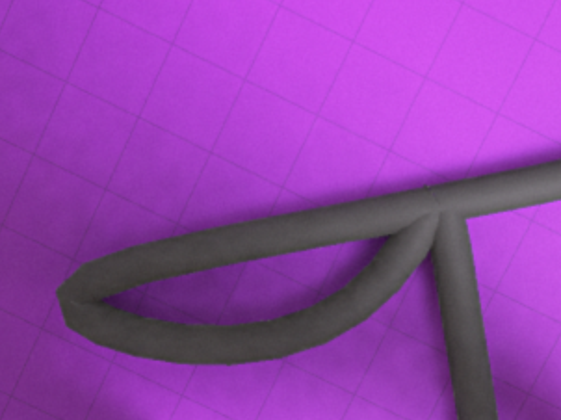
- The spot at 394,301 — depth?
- 4.6 in
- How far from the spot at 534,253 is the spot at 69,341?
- 3.1 in
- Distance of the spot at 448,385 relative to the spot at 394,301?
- 0.7 in
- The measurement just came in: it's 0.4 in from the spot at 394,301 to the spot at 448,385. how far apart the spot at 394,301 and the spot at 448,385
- 0.4 in
